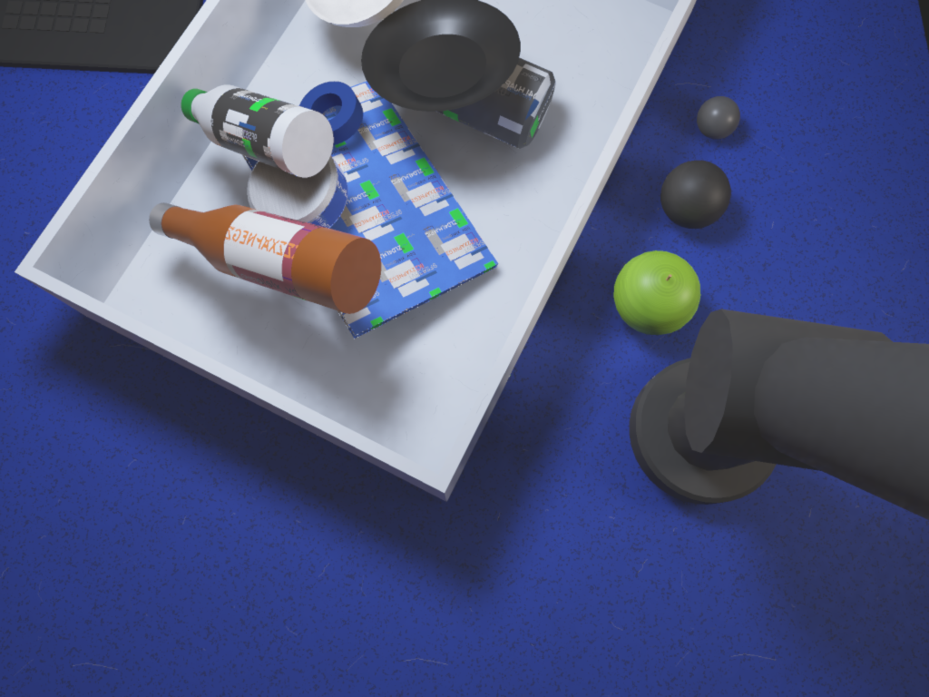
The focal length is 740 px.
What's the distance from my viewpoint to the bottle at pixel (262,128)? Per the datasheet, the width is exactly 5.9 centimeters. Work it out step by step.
Actual size ≈ 5.9 cm (your figure)
Endpoints: (245, 155), (267, 96)
Size in the image = √((267 - 245)² + (155 - 96)²) = 63 px
Depth = focal length × actual size / size in the image = 740 × 5.9 / 63 = 69.3 cm
